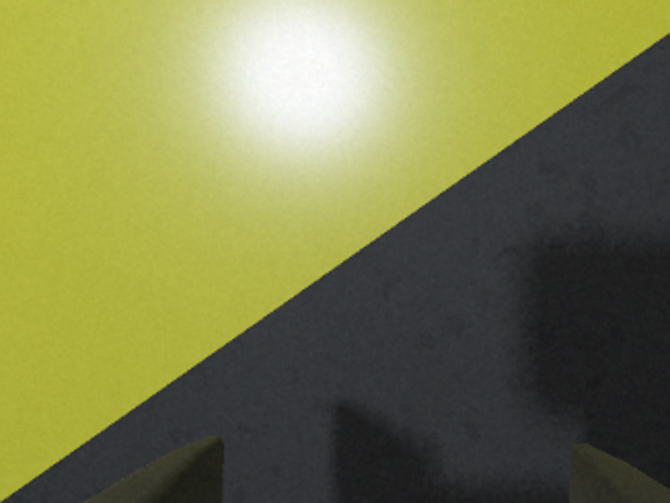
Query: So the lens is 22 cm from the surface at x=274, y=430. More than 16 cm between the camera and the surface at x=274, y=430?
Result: yes
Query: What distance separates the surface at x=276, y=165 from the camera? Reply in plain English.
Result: The surface at x=276, y=165 sits 21 cm from the camera.
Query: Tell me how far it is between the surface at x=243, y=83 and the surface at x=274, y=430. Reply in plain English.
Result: The segment joining the surface at x=243, y=83 and the surface at x=274, y=430 has a length of 10 cm.
